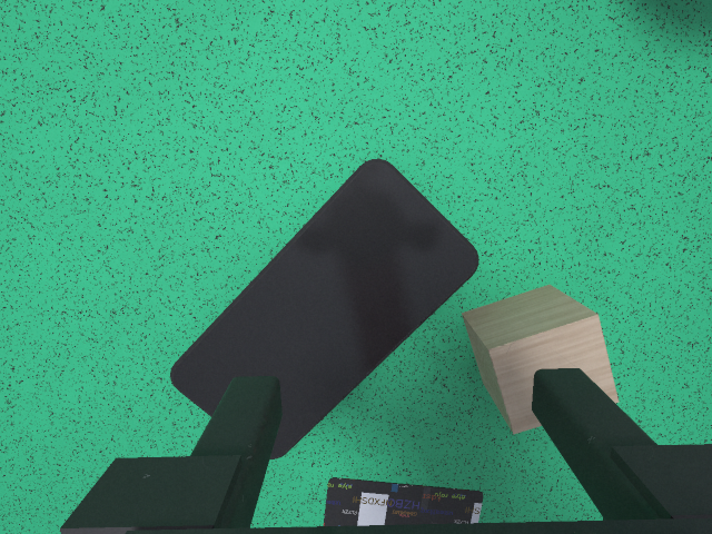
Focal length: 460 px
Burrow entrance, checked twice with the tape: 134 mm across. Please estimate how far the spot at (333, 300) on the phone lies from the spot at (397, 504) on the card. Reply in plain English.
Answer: Between the spot at (333, 300) on the phone and the spot at (397, 504) on the card, the distance is 125 mm.
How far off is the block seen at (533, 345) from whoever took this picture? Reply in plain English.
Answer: The z-distance from the camera to the block seen at (533, 345) is 183 mm.
